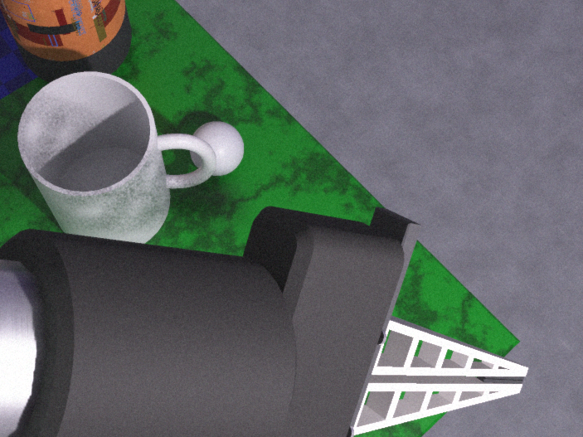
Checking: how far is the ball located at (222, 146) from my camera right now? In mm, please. 684
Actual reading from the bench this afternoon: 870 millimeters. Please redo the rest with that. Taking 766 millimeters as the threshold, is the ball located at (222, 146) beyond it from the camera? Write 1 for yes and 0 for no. 1
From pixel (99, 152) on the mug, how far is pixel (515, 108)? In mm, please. 1465
